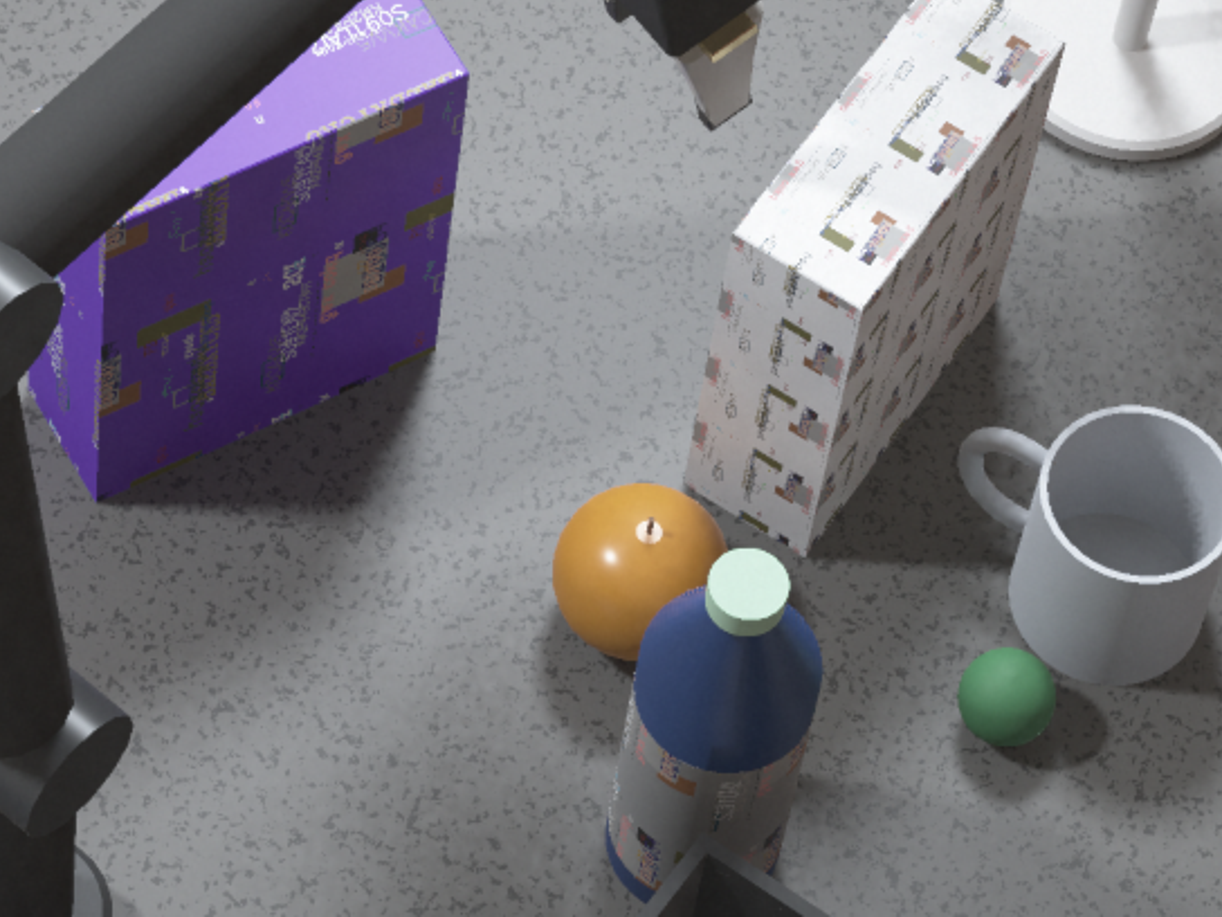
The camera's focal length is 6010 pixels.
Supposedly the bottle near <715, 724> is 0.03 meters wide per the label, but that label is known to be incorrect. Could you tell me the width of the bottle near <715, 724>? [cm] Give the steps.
Depth ≈ 226.5 cm
Opposite edges: (627, 711), (805, 746)
Apparent size = √((805 - 627)² + (746 - 711)²) = 181 px
Real size = depth × apparent size / focal length = 226.5 × 181 / 6010 = 6.8 cm
